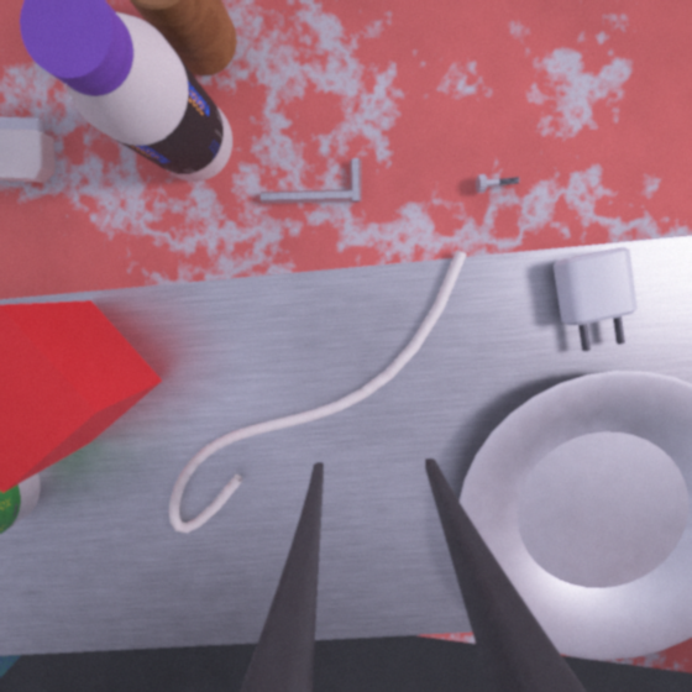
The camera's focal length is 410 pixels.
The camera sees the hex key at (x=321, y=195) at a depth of 22.8 centimeters.
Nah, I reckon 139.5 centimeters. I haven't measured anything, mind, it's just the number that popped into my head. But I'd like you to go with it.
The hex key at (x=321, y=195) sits 22.8 centimeters from the camera.
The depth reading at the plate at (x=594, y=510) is 24.8 centimeters.
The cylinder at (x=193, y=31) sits 18.9 centimeters from the camera.
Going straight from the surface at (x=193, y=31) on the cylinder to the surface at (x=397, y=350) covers 18.7 centimeters.
